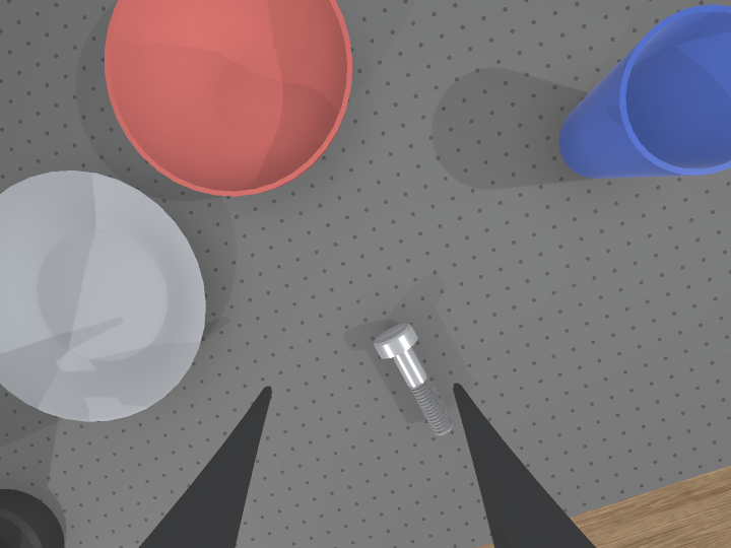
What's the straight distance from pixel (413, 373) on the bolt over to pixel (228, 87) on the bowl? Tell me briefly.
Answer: About 0.241 metres apart.
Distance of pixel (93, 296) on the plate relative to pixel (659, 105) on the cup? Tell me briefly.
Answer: Around 0.417 metres, point to point.
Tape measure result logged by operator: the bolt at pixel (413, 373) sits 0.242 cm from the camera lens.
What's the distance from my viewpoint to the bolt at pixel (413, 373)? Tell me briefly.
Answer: It looks closer to 0.242 metres, so I'd double-check that 0.242 cm.
